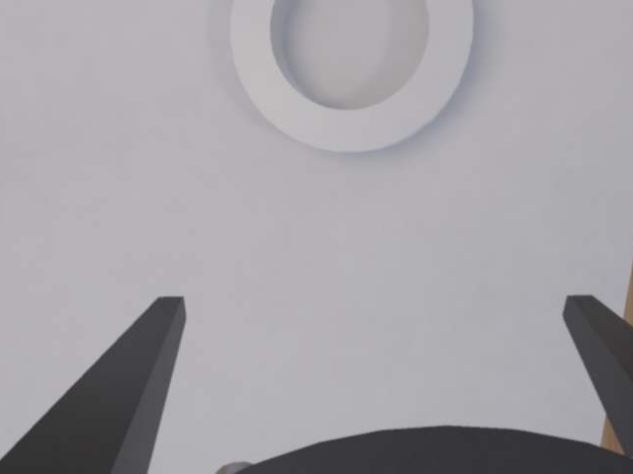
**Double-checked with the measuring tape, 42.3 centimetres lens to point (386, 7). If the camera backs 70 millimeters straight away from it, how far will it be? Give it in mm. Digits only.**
493

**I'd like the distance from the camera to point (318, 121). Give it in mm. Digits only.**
409

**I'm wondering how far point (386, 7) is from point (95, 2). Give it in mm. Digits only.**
216

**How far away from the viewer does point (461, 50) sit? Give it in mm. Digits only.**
386

